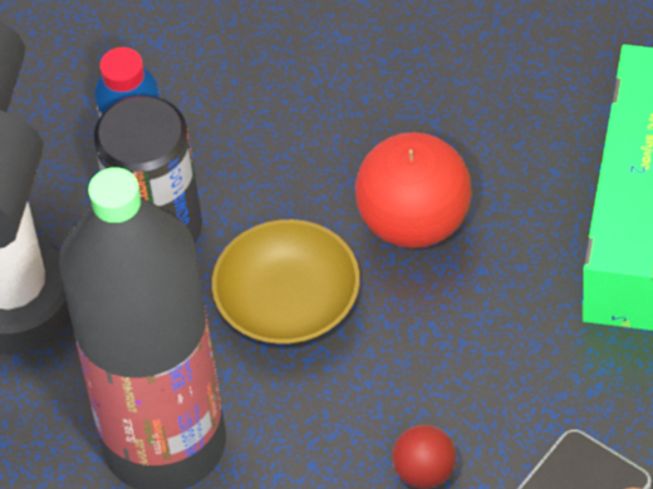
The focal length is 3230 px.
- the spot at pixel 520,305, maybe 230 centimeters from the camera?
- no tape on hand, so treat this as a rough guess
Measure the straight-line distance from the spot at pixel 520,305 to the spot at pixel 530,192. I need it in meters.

0.1

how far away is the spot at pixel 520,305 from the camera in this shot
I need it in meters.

2.33

